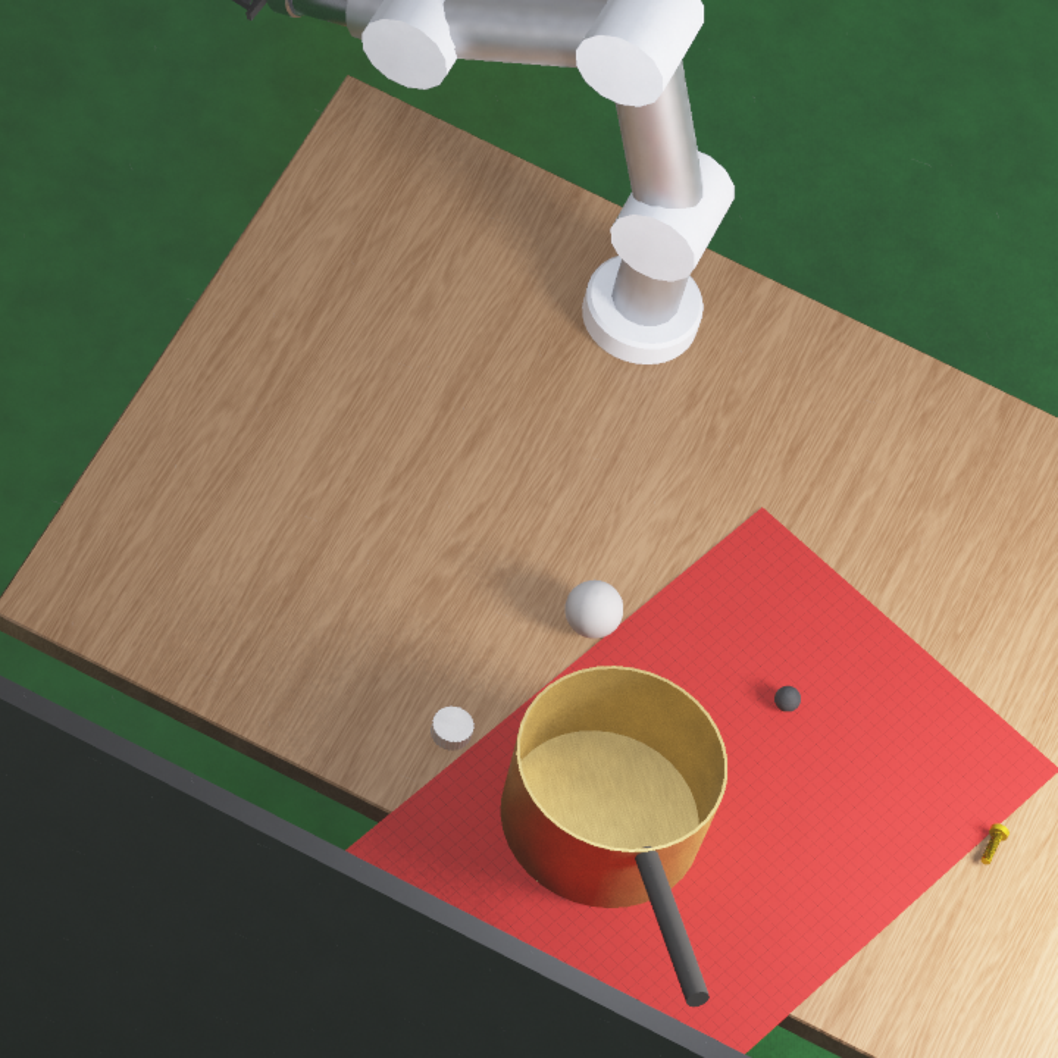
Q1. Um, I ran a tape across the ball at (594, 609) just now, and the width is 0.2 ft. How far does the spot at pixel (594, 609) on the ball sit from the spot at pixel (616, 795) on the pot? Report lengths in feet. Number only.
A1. 0.7

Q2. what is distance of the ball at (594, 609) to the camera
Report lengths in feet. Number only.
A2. 17.1

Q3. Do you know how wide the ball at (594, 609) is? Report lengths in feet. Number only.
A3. 0.2

